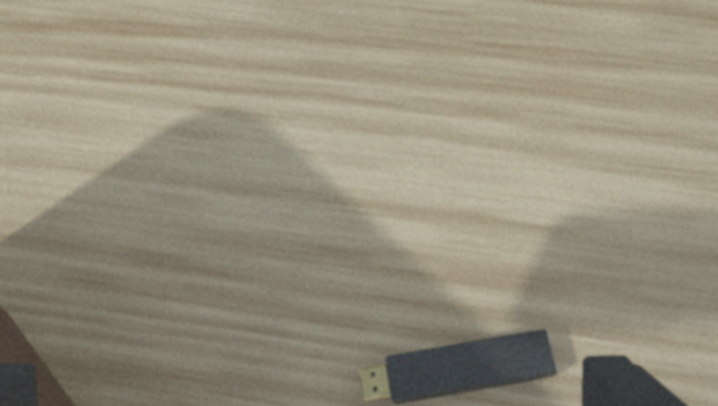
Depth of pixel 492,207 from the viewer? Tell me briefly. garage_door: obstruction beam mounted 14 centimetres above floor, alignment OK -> Roughly 21.3 centimetres.
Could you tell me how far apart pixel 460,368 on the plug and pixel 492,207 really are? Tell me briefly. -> My estimate is 4.7 centimetres.
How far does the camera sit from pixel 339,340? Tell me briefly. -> 20.2 centimetres, roughly.
